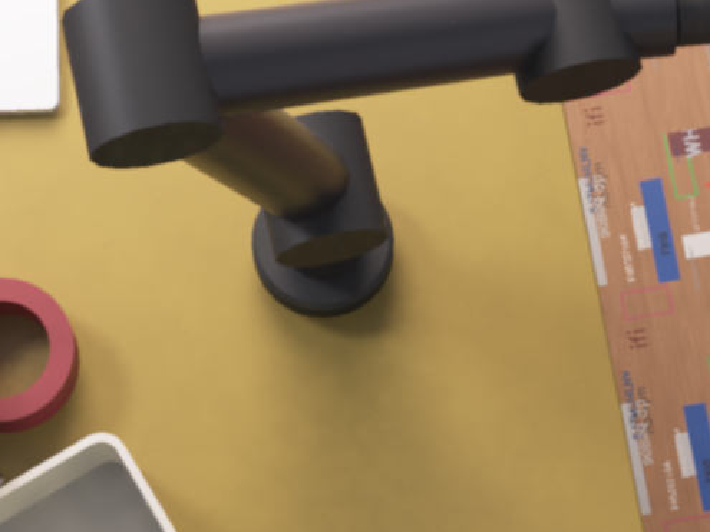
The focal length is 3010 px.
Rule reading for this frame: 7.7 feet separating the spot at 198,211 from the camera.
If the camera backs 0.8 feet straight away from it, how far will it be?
8.5 feet
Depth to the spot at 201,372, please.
7.6 feet
